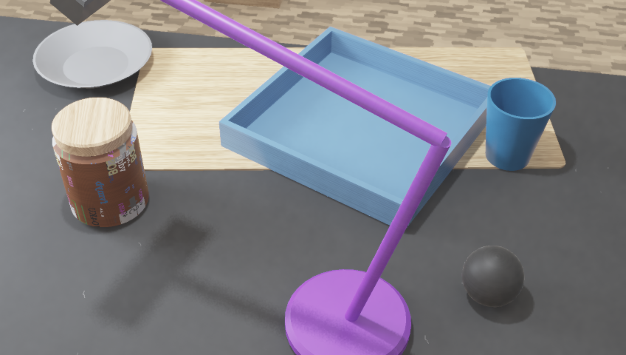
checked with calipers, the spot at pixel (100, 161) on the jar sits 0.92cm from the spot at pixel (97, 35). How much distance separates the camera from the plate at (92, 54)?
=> 102cm
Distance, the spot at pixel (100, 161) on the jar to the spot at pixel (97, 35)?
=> That 0.92cm doesn't fit this picture. I'd estimate 35.3cm.
